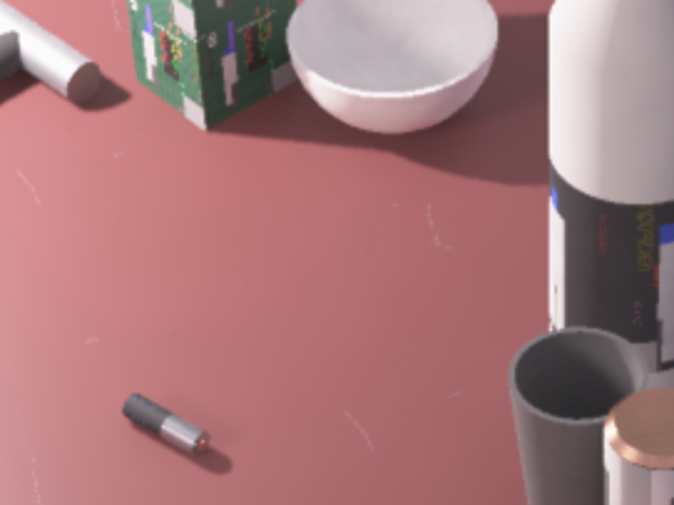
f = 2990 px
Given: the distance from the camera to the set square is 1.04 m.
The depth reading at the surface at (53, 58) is 1.79 m.
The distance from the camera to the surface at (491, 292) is 1.65 m.
